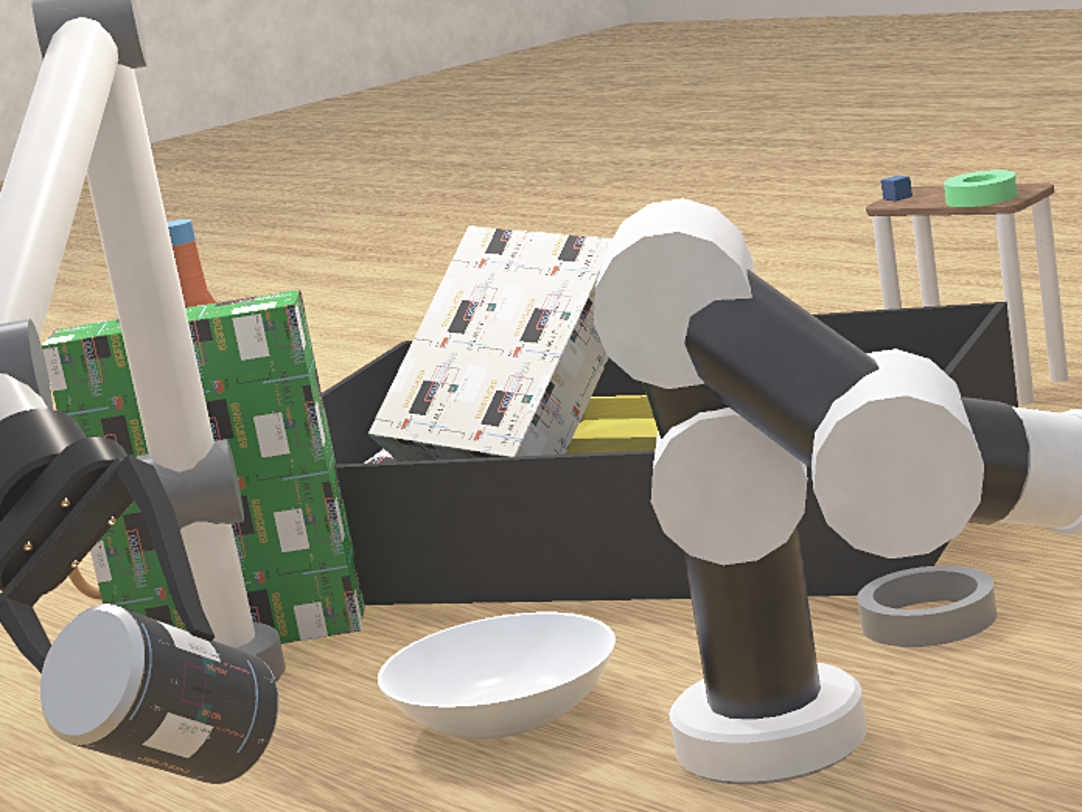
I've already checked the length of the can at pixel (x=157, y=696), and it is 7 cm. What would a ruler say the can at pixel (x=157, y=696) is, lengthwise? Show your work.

True span ~ 7.0 cm (your figure)
No estimate is needed, so the answer is 7.0 cm.
